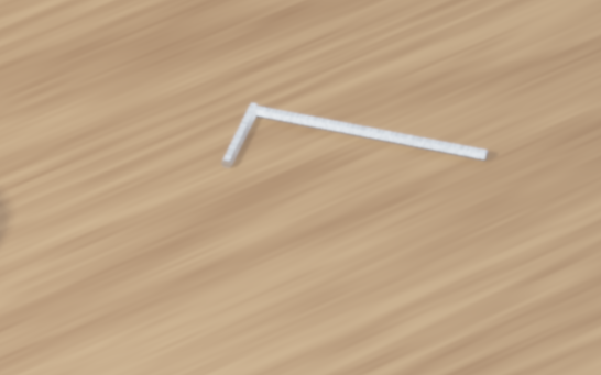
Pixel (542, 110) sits 1.3 m from the camera.
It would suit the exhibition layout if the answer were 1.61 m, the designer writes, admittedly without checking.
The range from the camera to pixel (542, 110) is 1.3 m.
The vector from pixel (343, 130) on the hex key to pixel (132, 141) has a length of 0.07 m.
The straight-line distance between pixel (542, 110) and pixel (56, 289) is 0.18 m.
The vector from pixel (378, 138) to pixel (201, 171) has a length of 0.06 m.
